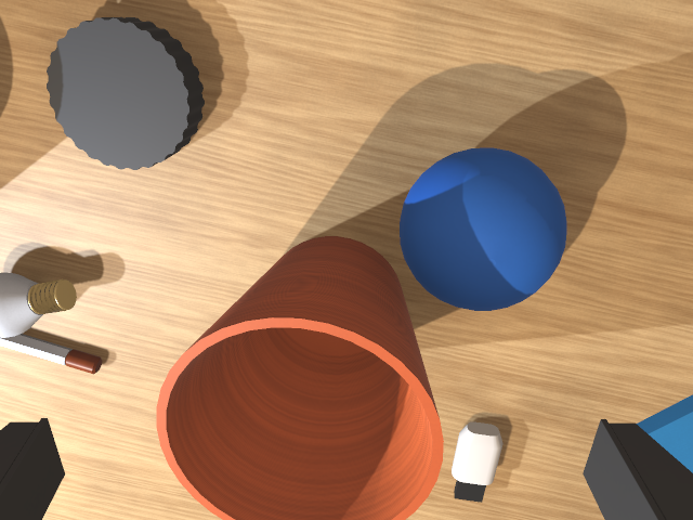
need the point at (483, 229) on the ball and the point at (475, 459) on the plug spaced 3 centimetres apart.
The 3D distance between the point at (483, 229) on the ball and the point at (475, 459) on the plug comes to 13.9 centimetres.
